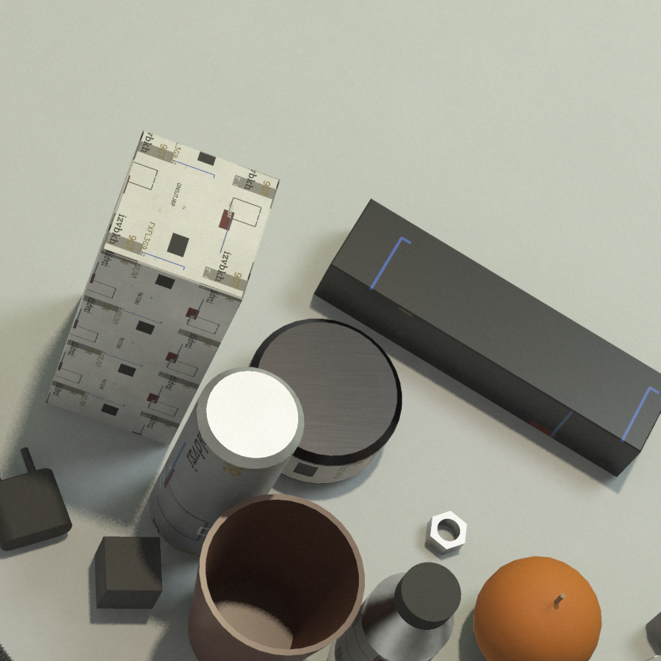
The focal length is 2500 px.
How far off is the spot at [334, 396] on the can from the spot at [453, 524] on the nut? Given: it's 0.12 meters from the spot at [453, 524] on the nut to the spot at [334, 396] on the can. 0.12 meters
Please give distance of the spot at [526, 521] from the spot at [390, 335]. about 0.16 meters
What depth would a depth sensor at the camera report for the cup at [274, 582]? about 1.62 meters
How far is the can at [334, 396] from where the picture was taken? about 1.66 meters
